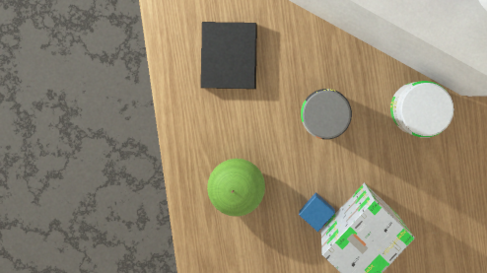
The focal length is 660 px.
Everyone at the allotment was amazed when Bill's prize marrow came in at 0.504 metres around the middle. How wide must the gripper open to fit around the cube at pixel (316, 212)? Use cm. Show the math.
Depth ~ 91.0 cm
Opposite edges: (307, 203), (327, 221)
Span in the image = sqrt((327 - 307)**2 + (221 - 203)**2) = 27 px
Physical span = depth * span in the image / focal length = 91.0 * 27 / 660 = 3.7 cm
